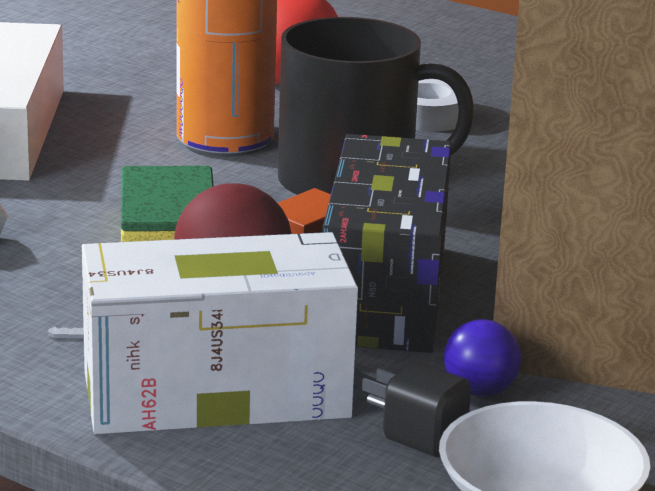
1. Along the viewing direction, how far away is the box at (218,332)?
92.9 cm
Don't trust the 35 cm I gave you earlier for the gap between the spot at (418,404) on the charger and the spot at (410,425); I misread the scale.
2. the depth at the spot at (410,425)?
92.9 cm
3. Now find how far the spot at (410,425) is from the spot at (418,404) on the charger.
1.4 cm
